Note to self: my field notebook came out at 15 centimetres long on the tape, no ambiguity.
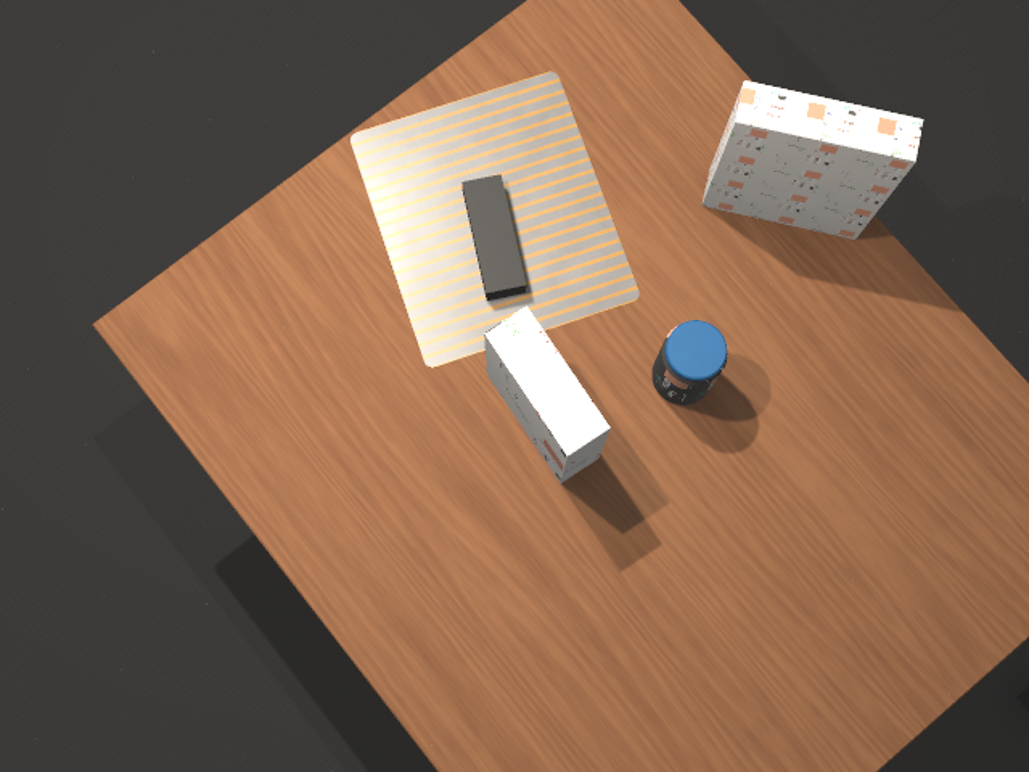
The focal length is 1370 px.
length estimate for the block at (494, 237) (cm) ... 16
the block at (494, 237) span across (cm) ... 5
